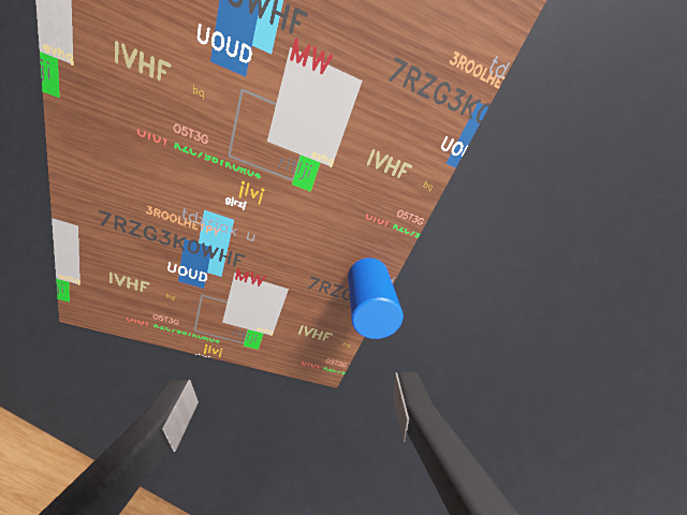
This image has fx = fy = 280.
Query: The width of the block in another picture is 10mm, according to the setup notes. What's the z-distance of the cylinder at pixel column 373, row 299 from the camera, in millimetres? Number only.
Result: 174
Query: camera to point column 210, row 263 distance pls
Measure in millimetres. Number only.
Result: 224
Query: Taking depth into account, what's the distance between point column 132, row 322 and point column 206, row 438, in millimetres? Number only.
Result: 179
